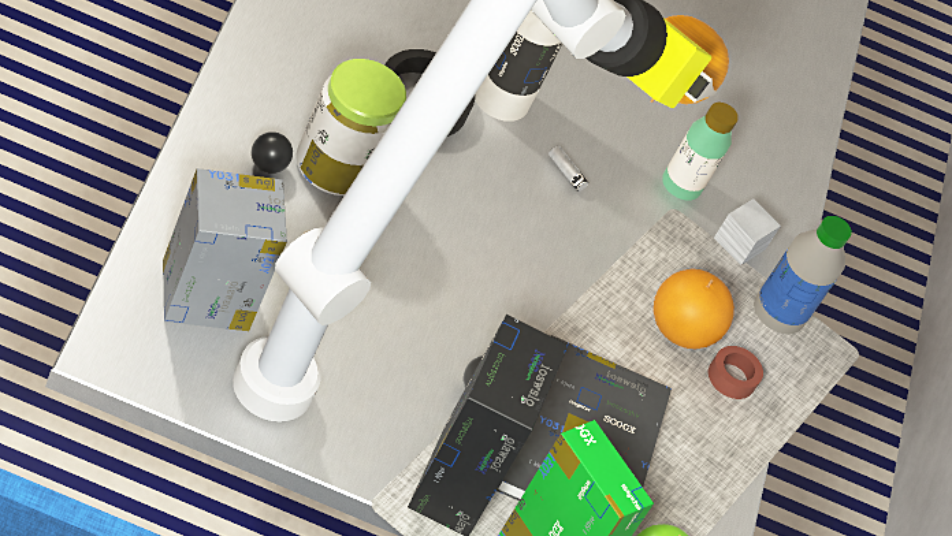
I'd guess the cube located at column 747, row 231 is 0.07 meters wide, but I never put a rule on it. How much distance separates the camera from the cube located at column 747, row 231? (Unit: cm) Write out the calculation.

True size ≈ 5.6 cm
Endpoints: (727, 251), (767, 211)
Apparent size = √((767 − 727)² + (251 − 211)²) = 57 px
Focal length ≈ 2500 px
Distance from the camera = focal length × true size / apparent size = 2500 × 5.6 / 57 = 245.6 cm
